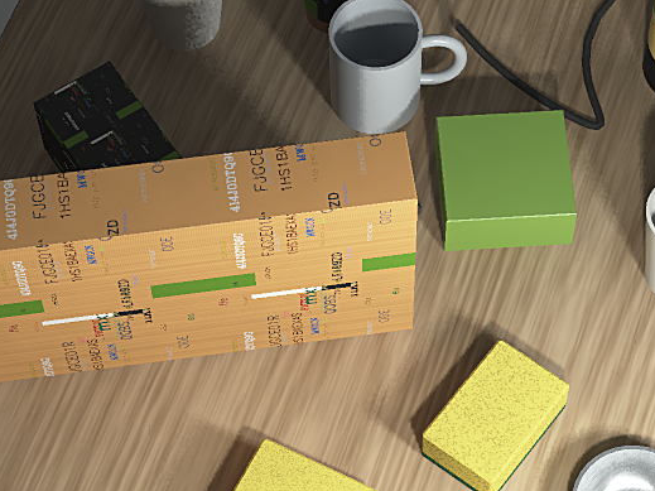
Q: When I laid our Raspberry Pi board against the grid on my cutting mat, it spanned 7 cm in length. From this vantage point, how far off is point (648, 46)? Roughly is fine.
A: Estimated at 177 cm.
